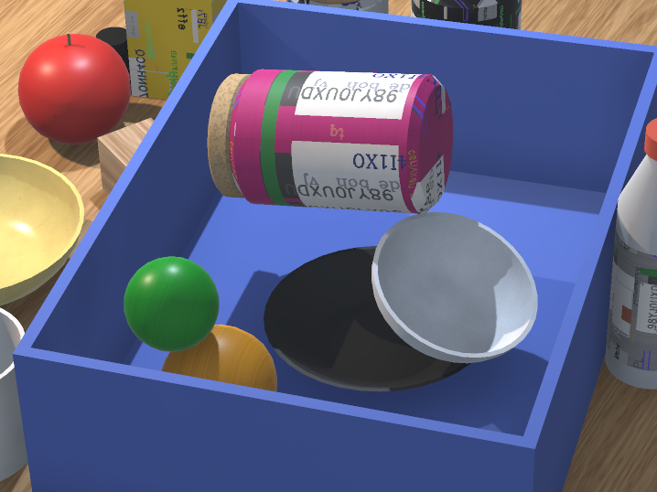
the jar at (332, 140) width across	0.08 meters
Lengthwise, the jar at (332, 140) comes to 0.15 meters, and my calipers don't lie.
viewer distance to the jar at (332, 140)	1.34 meters
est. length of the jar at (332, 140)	0.15 meters
